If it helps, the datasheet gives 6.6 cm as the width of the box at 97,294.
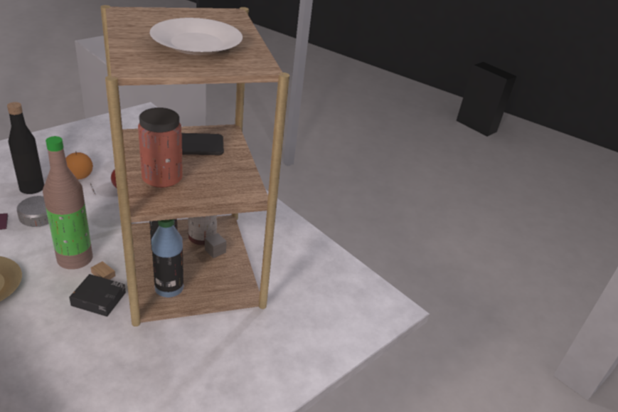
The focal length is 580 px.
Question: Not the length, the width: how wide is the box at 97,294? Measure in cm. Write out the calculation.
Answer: Real span ≈ 6.6 cm (your figure)
Answer: 6.6 cm
